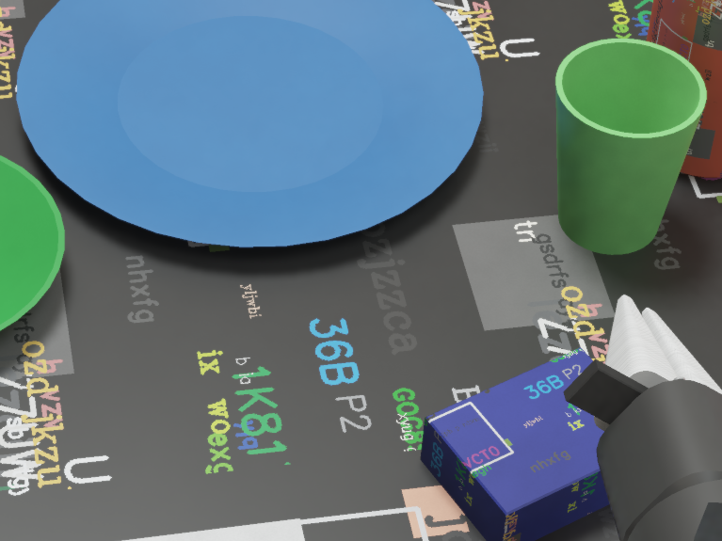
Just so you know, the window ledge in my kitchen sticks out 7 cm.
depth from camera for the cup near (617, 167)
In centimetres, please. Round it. 111
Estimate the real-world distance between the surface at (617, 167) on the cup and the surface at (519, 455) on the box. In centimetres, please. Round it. 16
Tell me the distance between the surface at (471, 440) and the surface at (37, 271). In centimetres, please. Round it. 23
